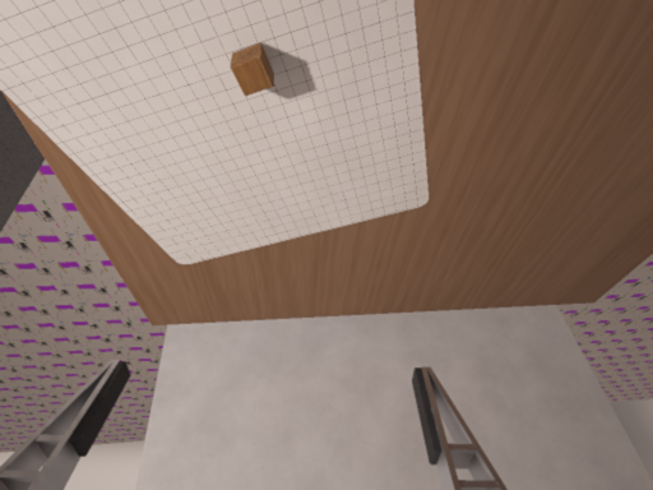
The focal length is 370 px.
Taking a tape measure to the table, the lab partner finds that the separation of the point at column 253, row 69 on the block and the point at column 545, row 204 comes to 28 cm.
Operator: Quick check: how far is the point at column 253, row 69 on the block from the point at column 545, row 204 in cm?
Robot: 28 cm
